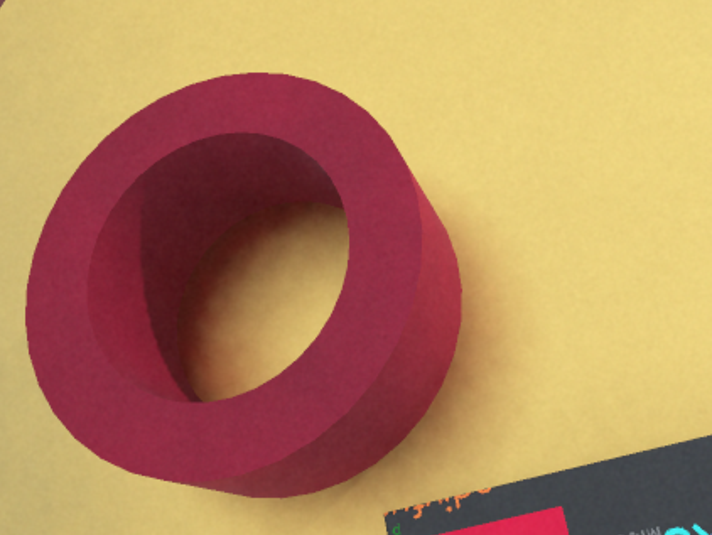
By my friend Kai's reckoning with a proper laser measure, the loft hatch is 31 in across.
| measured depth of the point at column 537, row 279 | 9.7 in |
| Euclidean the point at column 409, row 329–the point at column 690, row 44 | 5.3 in |
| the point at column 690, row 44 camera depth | 10.1 in |
